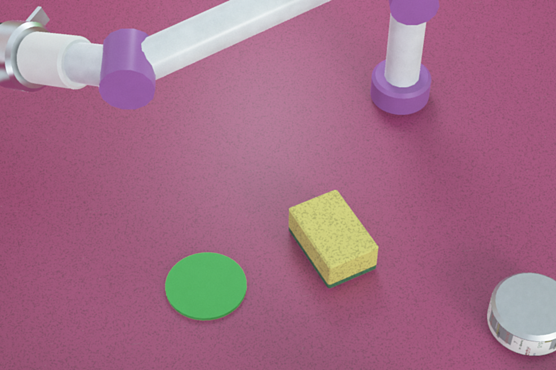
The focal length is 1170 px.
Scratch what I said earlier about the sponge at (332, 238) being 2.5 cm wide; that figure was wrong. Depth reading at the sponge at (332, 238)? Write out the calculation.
Actual size ≈ 6.8 cm
Endpoints: (306, 256), (359, 220)
Apparent size = √((359 - 306)² + (256 - 220)²) = 64 px
Depth = focal length · actual size / apparent size = 1170 · 6.8 / 64 = 124.3 cm
